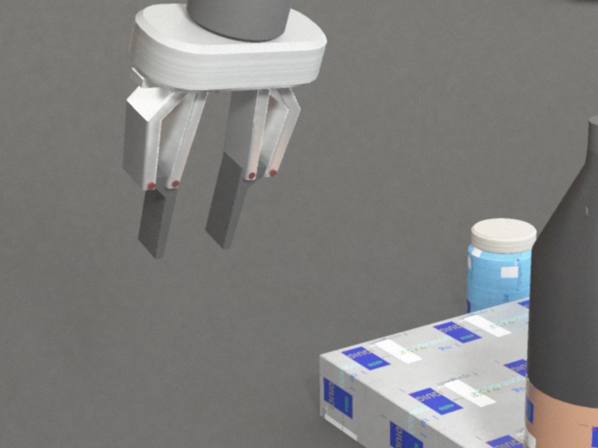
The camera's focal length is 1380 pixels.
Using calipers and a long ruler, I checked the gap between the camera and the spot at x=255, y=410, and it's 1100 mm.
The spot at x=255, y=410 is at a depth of 1100 mm.
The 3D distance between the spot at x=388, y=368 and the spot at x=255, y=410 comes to 122 mm.
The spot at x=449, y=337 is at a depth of 1098 mm.
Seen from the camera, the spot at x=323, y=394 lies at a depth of 1078 mm.
